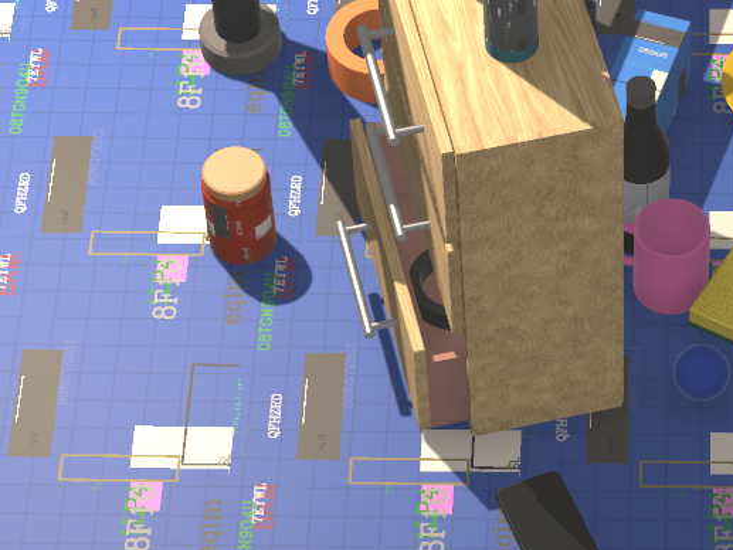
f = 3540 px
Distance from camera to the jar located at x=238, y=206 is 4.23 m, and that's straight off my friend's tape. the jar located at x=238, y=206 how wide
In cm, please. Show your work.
Distance: about 423.0 cm (as stated)
Edge pixels: (204, 210), (272, 200)
Apparent size = sqrt((272 - 204)^2 + (210 - 200)^2) = 69 px
Real size = distance * apparent size / focal length = 423.0 * 69 / 3540 = 8.2 cm
